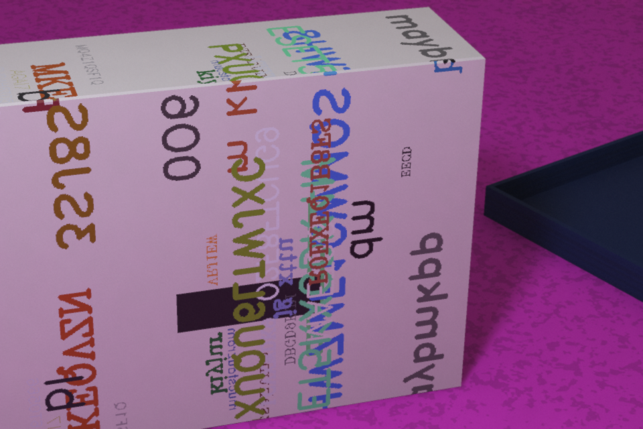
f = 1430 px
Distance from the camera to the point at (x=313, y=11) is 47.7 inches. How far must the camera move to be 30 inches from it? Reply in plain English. That would be 17.7 inches.
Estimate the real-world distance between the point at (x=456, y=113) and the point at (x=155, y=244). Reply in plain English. Straight line: 5.8 inches.
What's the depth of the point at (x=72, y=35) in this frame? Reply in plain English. It's 45.3 inches away.
